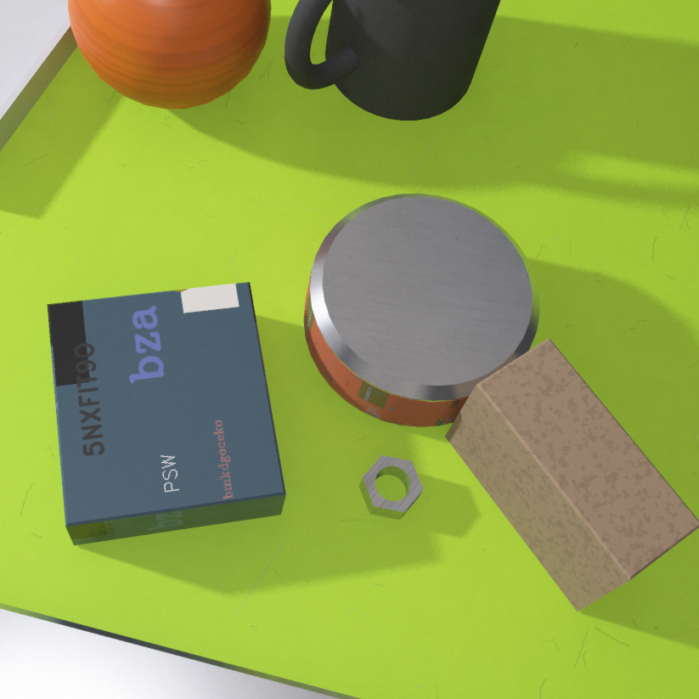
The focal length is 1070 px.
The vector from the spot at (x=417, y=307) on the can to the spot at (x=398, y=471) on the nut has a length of 0.06m.
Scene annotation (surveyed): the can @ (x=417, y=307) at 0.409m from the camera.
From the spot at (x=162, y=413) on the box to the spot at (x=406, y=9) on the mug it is 0.188m.
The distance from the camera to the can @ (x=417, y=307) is 0.409m.
